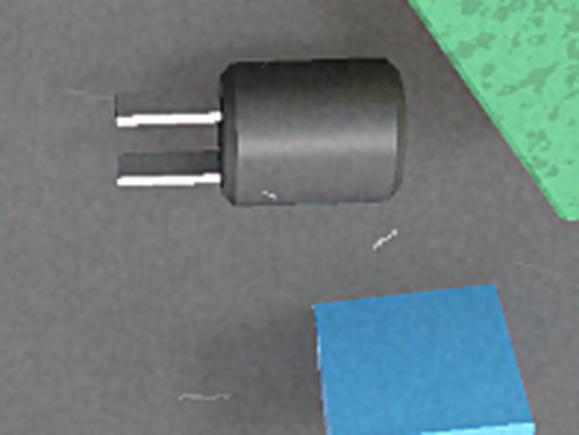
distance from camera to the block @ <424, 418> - 26.5 cm
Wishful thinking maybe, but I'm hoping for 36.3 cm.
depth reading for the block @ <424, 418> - 26.5 cm
